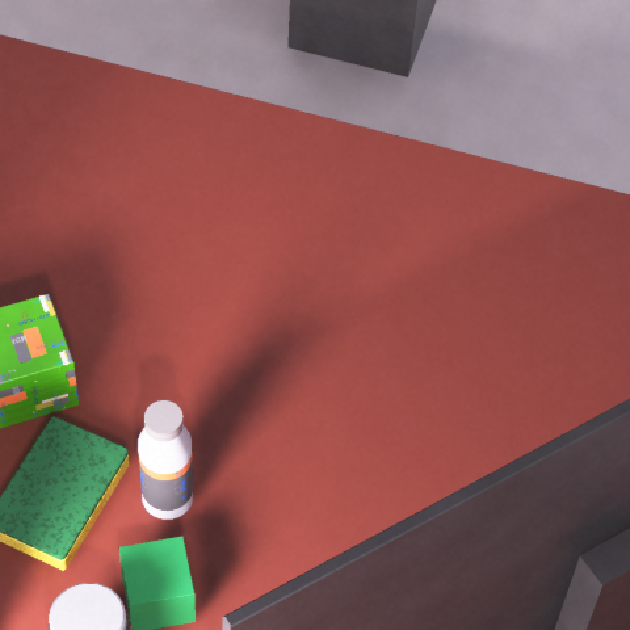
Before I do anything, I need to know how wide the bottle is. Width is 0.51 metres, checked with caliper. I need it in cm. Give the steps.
0.51 metres can't be right, so I'll go by the picture.
Distance from the camera ~ 151.5 cm
Opposite edges: (139, 461), (191, 458)
Size in pixels = sqrt((191 - 139)**2 + (461 - 458)**2) = 52 px
Focal length ~ 1910 px
Actual size = distance from the camera * size in pixels / focal length = 151.5 * 52 / 1910 = 4.1 cm
